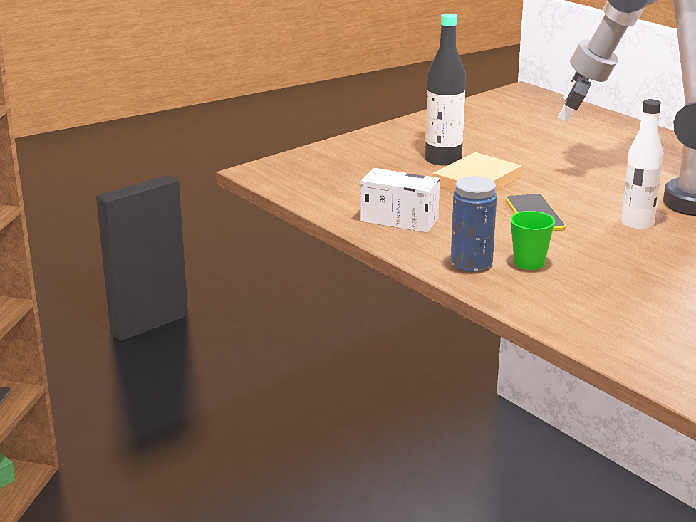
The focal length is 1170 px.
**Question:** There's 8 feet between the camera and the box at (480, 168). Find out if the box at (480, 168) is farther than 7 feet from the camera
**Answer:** yes

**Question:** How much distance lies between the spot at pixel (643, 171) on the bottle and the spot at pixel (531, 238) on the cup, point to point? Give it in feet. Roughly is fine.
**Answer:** 1 foot

